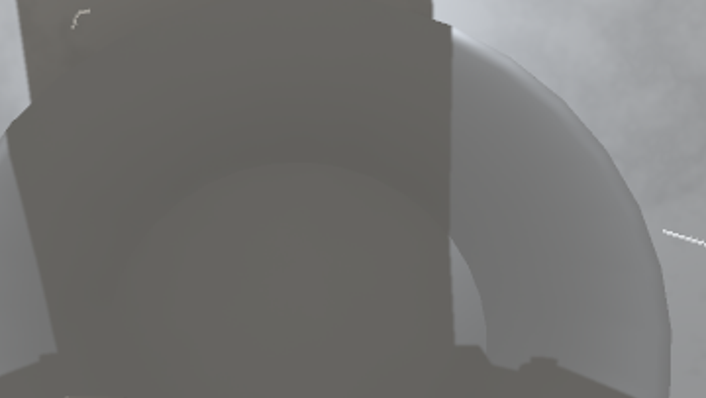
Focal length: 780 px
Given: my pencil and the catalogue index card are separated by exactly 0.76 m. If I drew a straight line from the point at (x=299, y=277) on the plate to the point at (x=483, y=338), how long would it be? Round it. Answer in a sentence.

From the point at (x=299, y=277) on the plate to the point at (x=483, y=338) it is 0.04 m.

